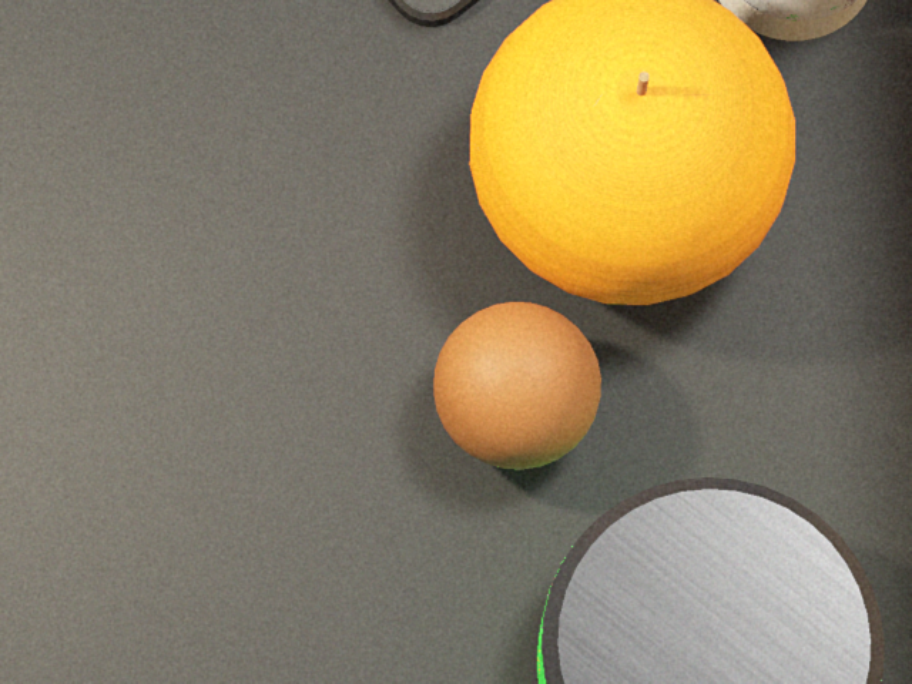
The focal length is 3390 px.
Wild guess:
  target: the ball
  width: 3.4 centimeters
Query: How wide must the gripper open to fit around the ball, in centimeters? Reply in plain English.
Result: Something like 4.2 centimeters.
